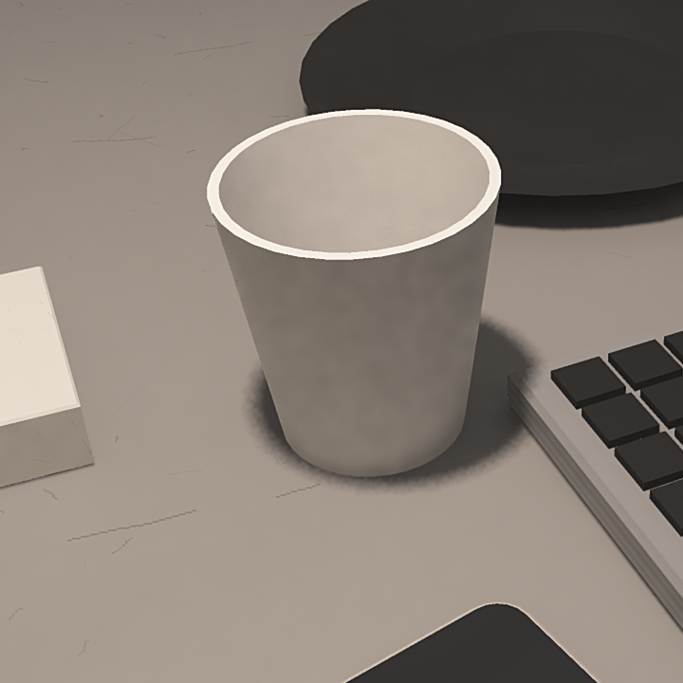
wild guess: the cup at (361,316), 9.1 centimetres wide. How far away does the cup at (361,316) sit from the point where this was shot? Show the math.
Actual size: about 6.9 cm
Opposite edges: (249, 328), (490, 249)
Size in the image = sqrt((490 - 249)^2 + (328 - 249)^2) = 254 px
Focal length: about 1460 px
Depth = focal length * actual size / size in the image = 1460 * 6.9 / 254 = 39.7 cm
